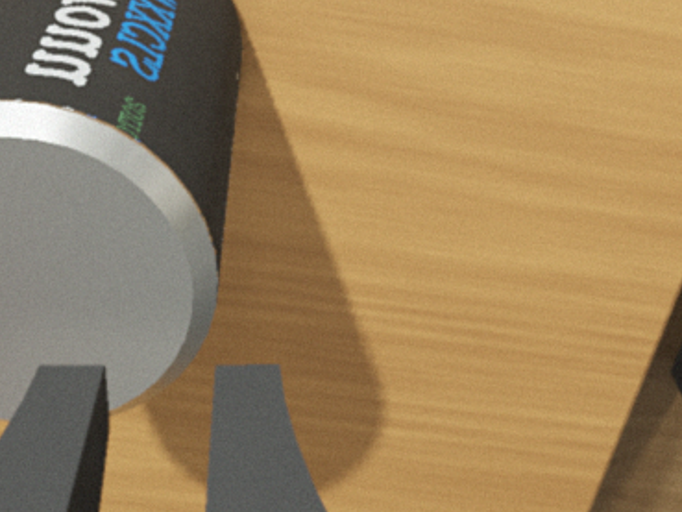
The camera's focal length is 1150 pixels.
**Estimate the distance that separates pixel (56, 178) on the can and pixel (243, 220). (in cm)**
approx. 14.6 cm

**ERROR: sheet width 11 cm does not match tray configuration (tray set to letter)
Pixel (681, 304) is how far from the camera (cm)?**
approx. 111.6 cm

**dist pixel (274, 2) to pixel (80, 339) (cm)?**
approx. 12.8 cm

